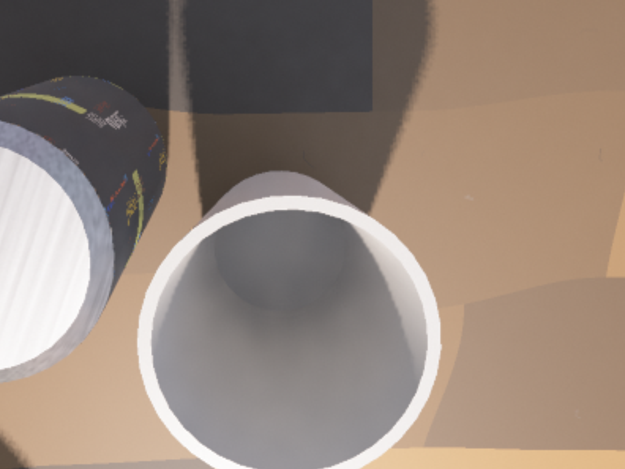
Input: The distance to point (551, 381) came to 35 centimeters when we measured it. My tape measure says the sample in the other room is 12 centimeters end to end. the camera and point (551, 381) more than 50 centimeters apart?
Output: no
